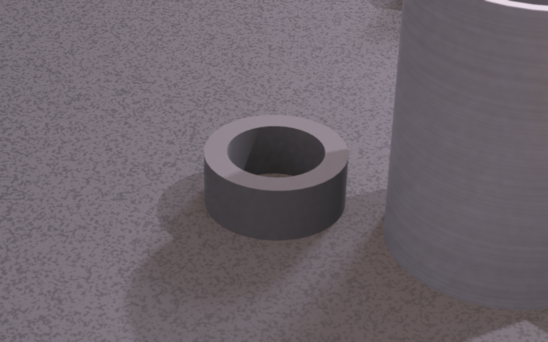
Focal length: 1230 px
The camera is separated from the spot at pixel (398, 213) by 37 centimetres.
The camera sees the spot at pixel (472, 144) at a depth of 34 centimetres.
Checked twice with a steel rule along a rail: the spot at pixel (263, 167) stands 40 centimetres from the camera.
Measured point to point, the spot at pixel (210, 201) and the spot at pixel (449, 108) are 9 centimetres apart.
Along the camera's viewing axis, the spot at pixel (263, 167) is 40 centimetres out.
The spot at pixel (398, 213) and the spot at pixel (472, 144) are 4 centimetres apart.
